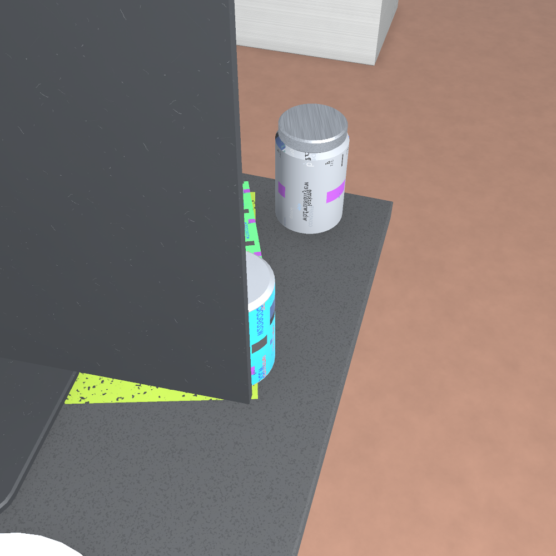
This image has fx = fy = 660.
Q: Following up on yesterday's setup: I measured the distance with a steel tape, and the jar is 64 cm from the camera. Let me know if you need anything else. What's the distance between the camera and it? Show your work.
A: Depth ≈ 64.0 cm, as given
Answer: 64.0 cm
